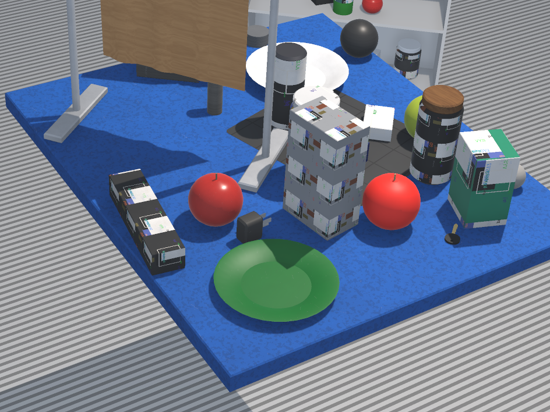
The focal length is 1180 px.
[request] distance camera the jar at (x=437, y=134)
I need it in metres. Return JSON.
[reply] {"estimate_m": 1.7}
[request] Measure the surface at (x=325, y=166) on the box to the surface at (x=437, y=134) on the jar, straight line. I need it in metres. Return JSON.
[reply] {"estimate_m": 0.21}
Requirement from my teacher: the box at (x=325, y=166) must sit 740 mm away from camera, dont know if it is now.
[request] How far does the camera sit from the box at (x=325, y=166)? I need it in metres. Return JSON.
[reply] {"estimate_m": 1.58}
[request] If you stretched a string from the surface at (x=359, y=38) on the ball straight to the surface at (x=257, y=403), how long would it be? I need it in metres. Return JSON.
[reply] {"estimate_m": 0.98}
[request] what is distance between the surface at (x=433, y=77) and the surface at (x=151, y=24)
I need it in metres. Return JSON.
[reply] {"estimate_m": 2.14}
